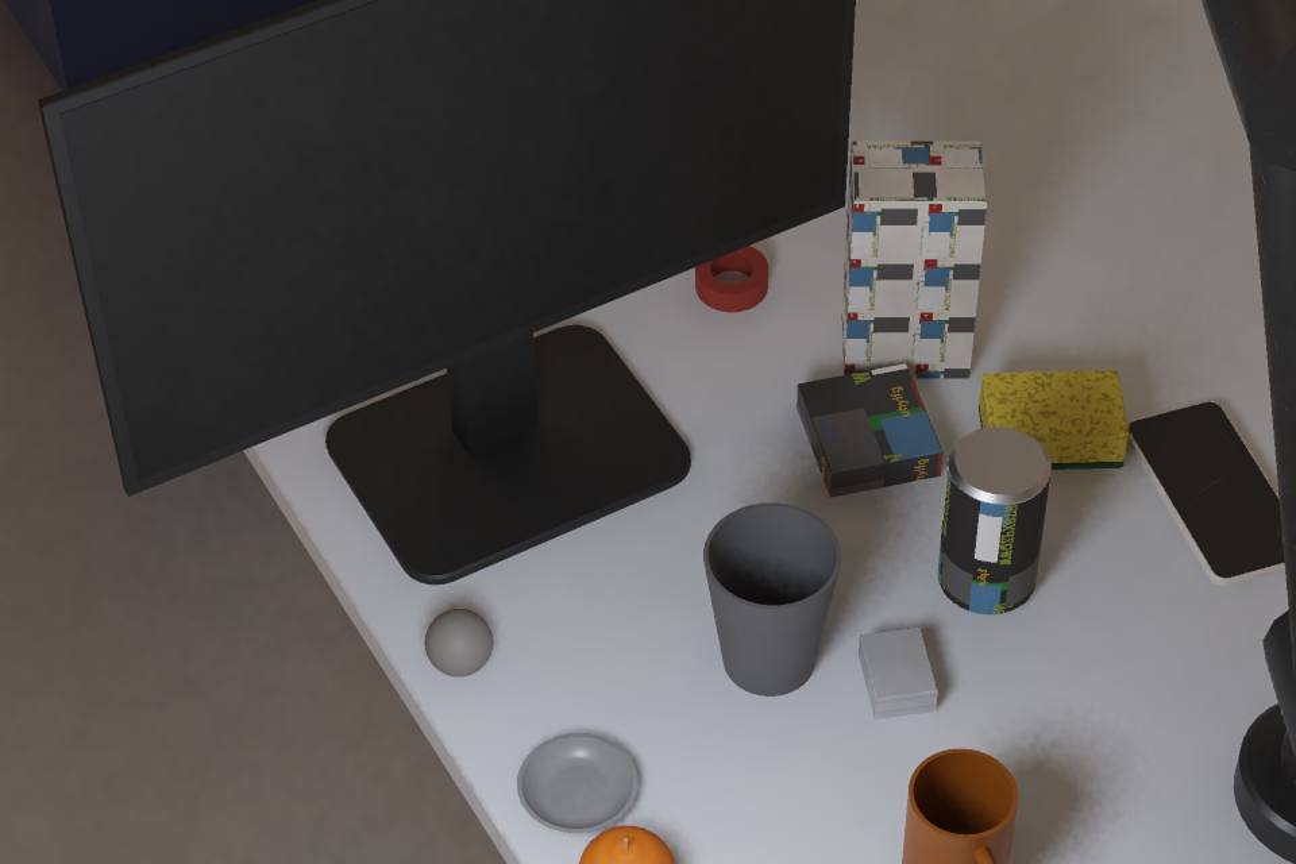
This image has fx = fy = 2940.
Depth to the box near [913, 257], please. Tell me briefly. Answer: The camera sees the box near [913, 257] at a depth of 2.01 m.
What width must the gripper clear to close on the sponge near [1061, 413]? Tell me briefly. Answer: Width-wise, the sponge near [1061, 413] comes in at 0.07 m.
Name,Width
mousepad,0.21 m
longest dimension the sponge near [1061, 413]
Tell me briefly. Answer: The longest visible dimension of the sponge near [1061, 413] is 0.1 m.
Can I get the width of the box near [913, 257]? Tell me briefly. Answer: The box near [913, 257] has a width of 0.09 m.
